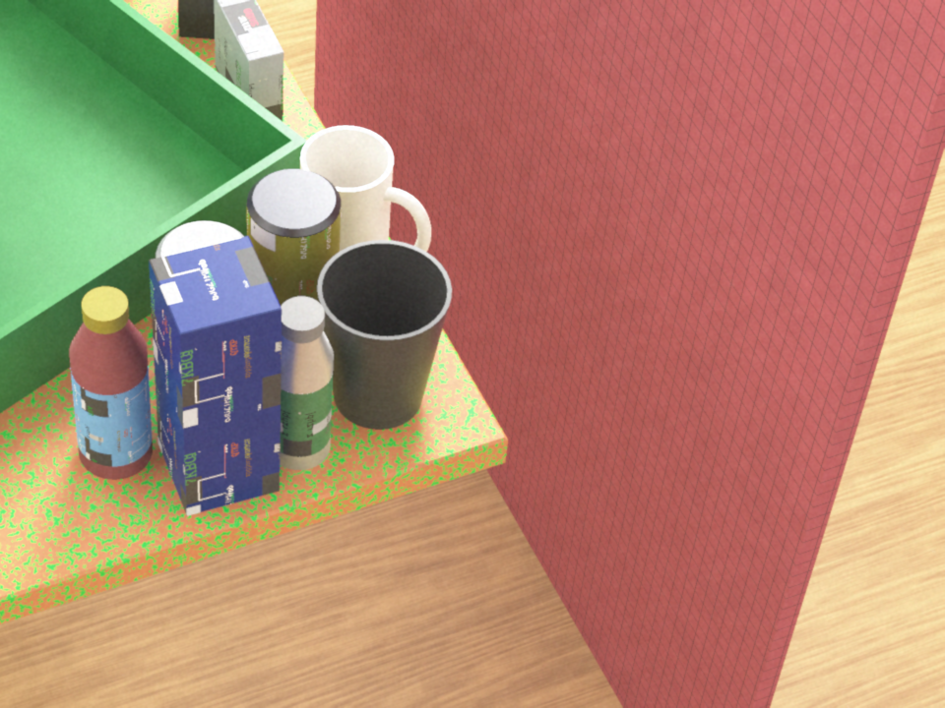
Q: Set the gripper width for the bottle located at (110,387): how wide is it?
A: about 0.05 m
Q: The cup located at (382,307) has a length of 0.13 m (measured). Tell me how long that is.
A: 0.13 m
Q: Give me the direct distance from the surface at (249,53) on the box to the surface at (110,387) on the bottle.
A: about 0.36 m
